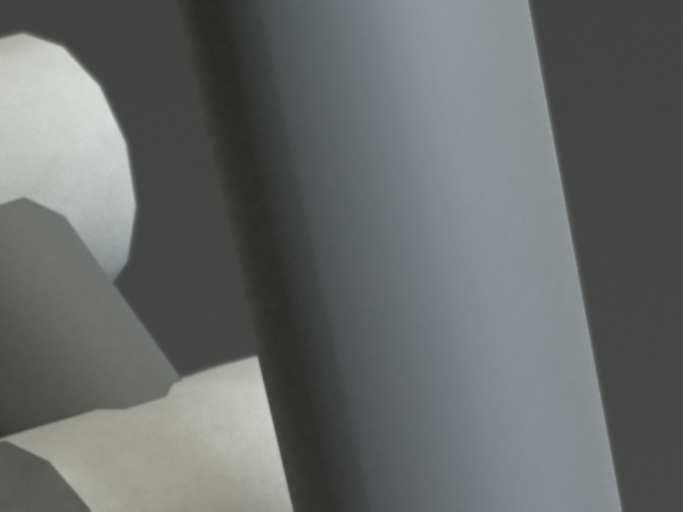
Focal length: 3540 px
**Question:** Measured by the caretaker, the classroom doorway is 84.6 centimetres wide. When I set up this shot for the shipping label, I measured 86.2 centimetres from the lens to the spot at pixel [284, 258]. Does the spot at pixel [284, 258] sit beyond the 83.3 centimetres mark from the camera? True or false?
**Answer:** True

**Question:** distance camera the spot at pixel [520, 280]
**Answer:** 86.6 centimetres

